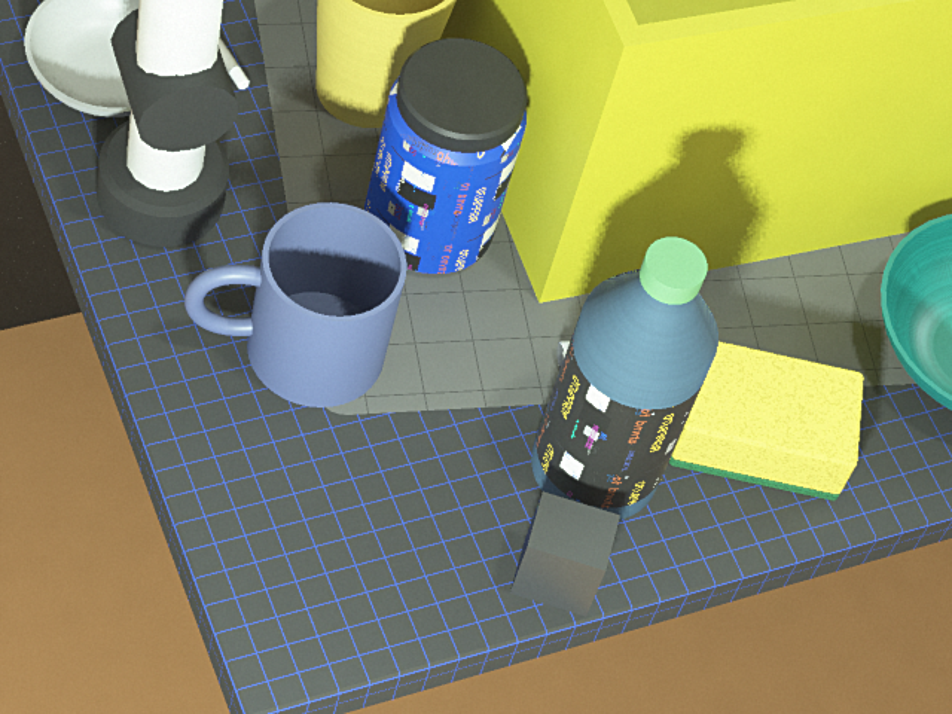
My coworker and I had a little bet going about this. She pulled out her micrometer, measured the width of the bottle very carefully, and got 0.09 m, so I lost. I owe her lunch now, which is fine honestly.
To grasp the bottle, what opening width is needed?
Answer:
Using the given value, 0.09 m.
